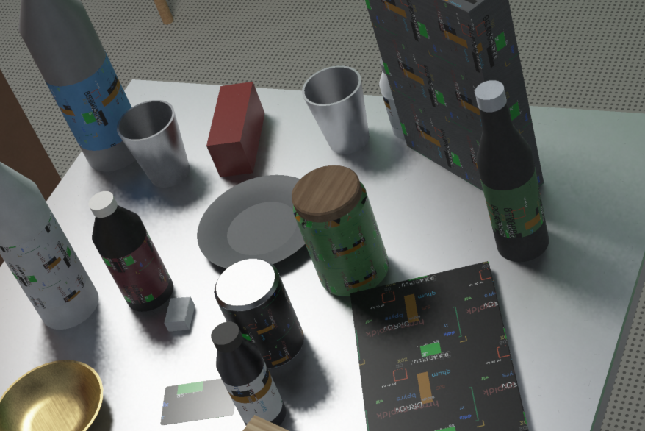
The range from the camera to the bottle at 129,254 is 4.8 ft.
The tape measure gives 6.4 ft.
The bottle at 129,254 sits 6.4 ft from the camera.
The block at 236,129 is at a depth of 7.2 ft.
